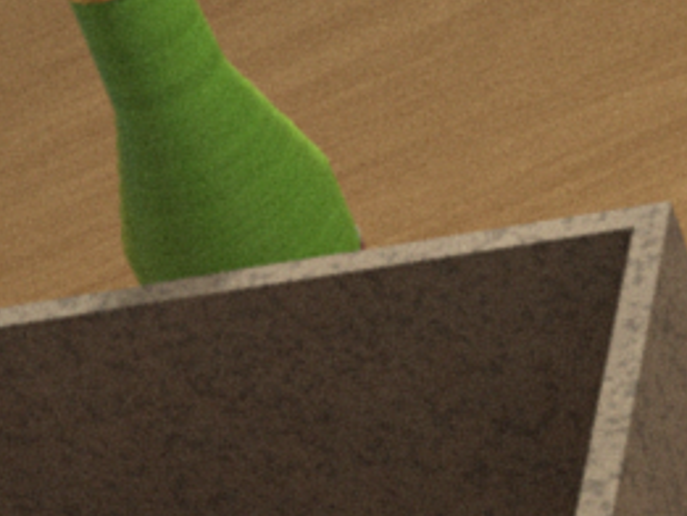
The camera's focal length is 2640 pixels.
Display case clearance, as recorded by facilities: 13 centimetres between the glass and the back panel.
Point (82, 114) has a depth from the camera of 306 centimetres.
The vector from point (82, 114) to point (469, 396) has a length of 248 centimetres.
